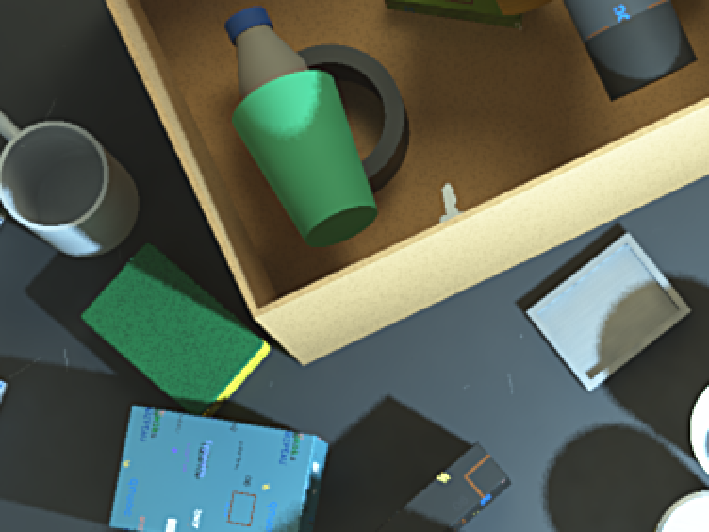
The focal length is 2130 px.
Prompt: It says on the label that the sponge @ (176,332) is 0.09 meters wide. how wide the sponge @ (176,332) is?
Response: 0.09 meters

